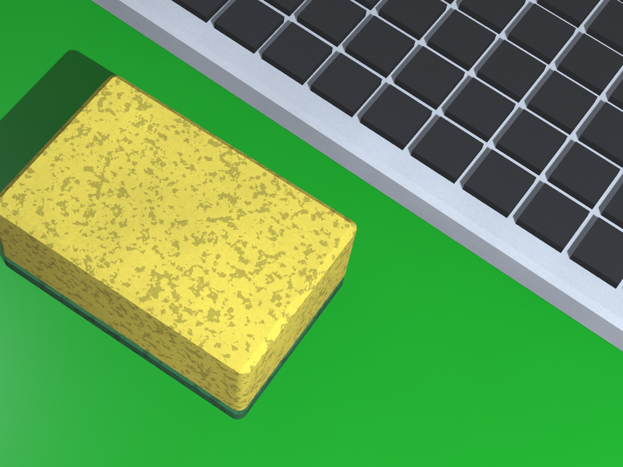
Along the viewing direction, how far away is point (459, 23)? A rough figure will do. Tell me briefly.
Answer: Estimated at 43 centimetres.
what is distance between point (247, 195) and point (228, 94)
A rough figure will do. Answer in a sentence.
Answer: I get 7 centimetres.
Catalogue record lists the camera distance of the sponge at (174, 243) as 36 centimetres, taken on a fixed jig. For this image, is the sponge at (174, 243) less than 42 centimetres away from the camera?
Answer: yes
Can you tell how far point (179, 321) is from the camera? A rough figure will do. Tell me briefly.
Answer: Depth: 35 centimetres.
